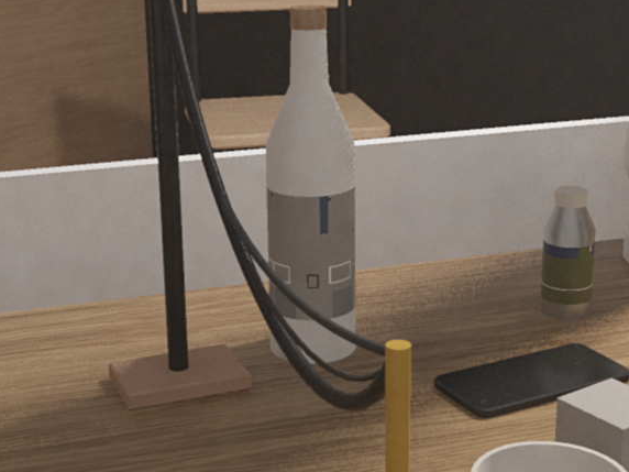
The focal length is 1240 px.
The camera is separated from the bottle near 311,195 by 102.3 cm.
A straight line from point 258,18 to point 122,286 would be 280.3 cm long.
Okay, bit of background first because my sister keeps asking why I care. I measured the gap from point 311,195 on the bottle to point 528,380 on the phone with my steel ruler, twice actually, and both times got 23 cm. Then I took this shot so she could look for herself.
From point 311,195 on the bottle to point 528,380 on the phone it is 23 cm.
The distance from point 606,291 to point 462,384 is 28.4 cm.
